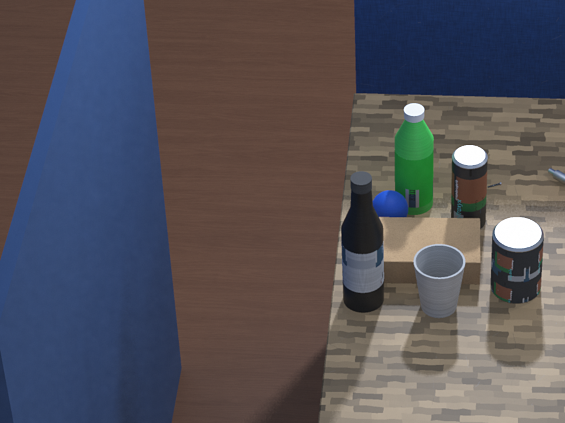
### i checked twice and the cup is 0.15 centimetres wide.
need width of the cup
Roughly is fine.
I think there's been a mix-up: it looks like 6 centimetres, not 0.15 centimetres.

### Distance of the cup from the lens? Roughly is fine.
293 centimetres

